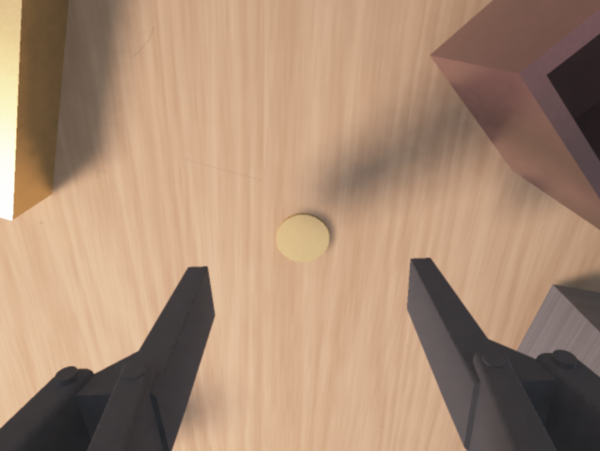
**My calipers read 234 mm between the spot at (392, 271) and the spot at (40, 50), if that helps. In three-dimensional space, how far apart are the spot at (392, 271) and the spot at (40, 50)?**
234 mm

